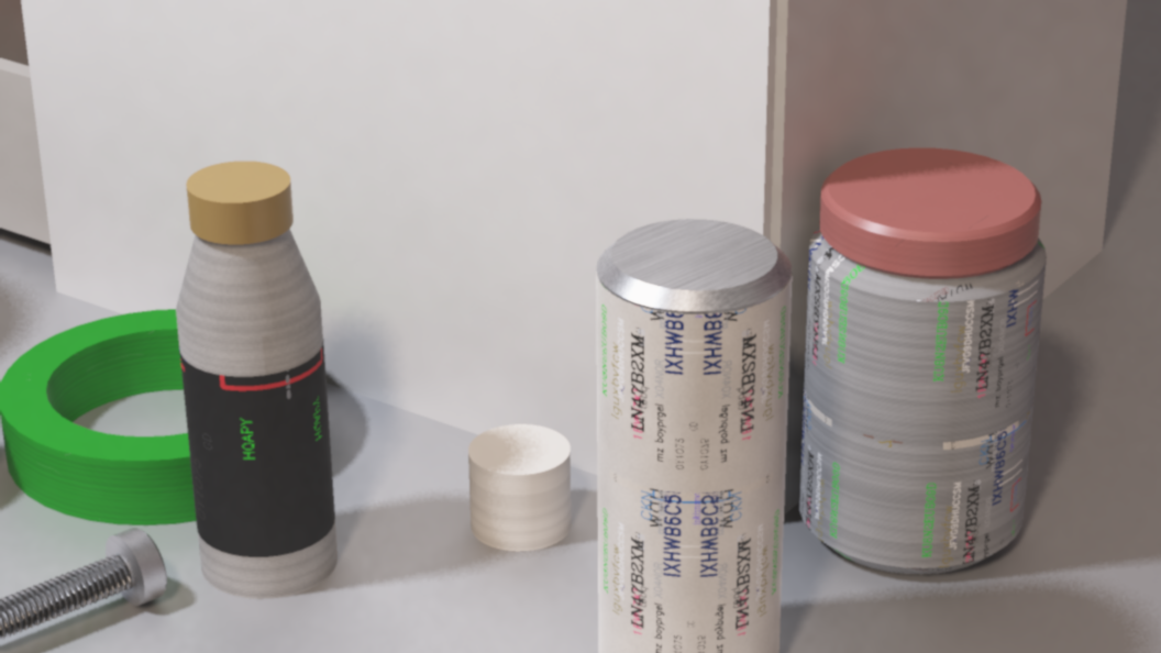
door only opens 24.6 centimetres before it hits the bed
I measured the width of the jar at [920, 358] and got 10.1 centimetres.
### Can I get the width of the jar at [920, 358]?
10.1 centimetres

